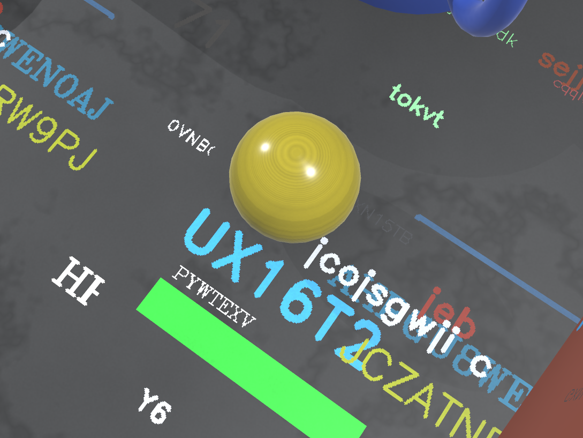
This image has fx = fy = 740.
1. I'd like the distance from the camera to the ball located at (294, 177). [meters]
0.204
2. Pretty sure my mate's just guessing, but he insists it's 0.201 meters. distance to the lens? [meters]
0.204
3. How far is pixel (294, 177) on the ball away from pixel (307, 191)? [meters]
0.005
